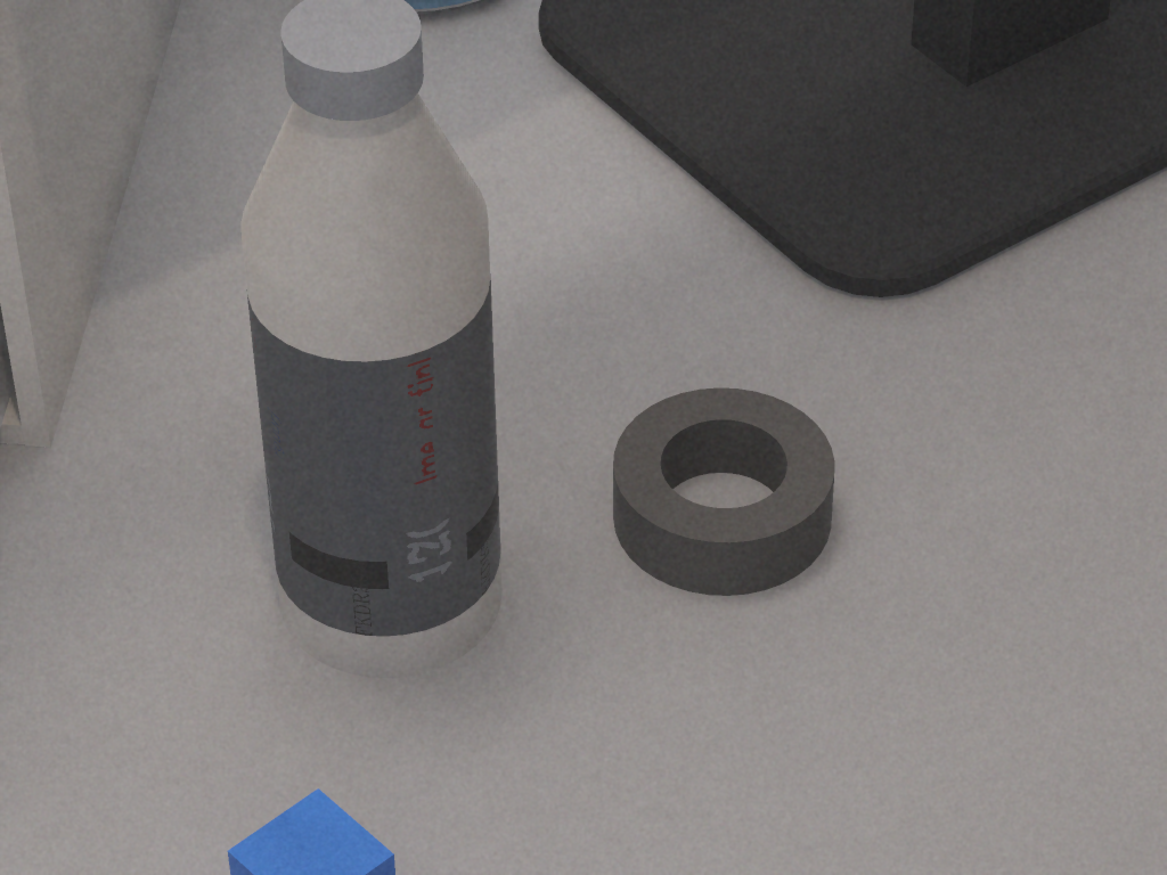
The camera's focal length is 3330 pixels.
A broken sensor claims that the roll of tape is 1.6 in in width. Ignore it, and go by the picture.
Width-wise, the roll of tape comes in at 2.2 in.
